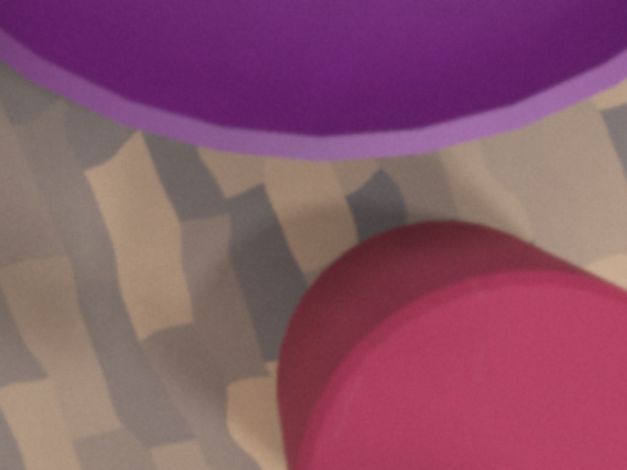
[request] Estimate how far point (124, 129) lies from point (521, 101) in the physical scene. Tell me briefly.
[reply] I'd say 6.3 centimetres.
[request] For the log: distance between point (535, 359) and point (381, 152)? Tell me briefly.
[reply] I'd say 3.7 centimetres.
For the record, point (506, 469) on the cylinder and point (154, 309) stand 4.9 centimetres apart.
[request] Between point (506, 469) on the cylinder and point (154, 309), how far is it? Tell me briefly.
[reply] Straight line: 4.9 centimetres.
